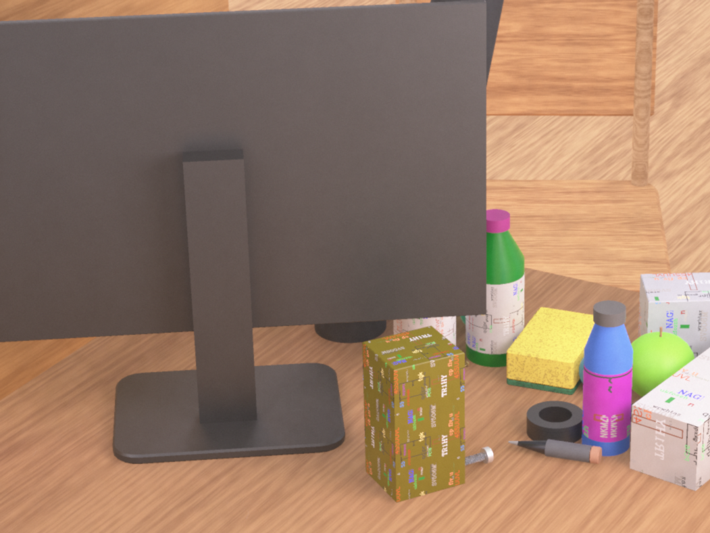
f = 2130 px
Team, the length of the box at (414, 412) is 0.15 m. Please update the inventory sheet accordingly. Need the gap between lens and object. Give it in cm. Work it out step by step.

True size ≈ 15.0 cm (as stated)
Opposite edges: (412, 330), (417, 496)
Size in the image = sqrt((417 - 412)^2 + (496 - 330)^2) = 166 px
Depth = focal length * true size / size in the image = 2130 * 15.0 / 166 = 192.5 cm
